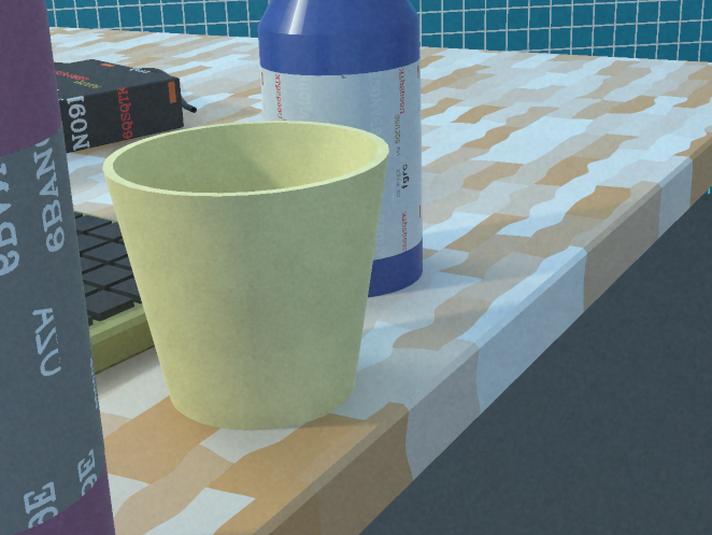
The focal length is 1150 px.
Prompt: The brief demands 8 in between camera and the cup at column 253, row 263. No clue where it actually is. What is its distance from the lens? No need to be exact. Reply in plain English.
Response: The cup at column 253, row 263 sits about 13 in away.

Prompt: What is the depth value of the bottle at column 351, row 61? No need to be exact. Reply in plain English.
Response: Its depth is about 16 in.

